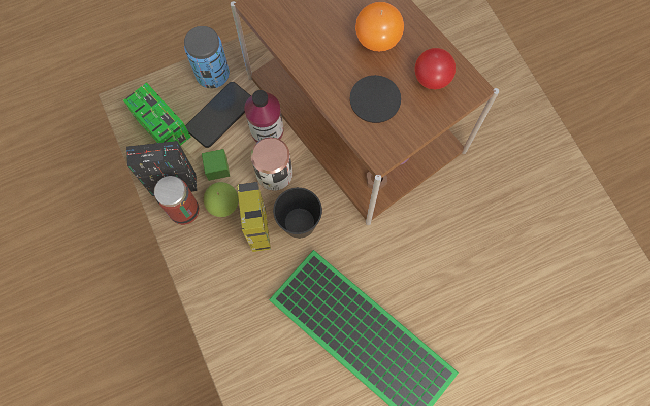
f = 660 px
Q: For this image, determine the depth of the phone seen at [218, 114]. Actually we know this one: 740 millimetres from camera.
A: 740 millimetres
